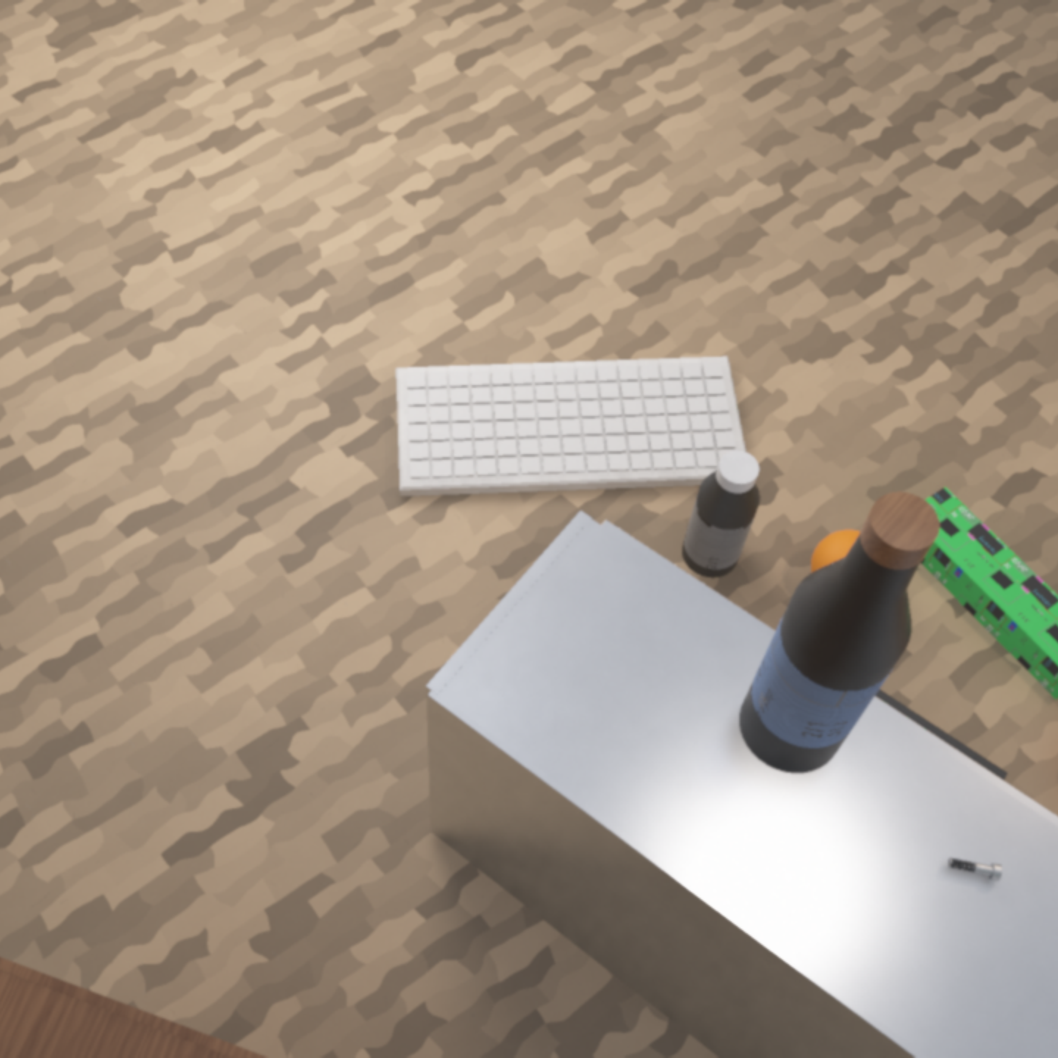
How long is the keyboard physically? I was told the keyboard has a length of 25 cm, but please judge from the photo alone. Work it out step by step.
Depth ≈ 119.8 cm
Endpoints: (399, 432), (740, 420)
Apparent size = √((740 - 399)² + (432 - 420)²) = 341 px
Focal length ≈ 1370 px
Physical size = depth × apparent size / focal length = 119.8 × 341 / 1370 = 29.8 cm
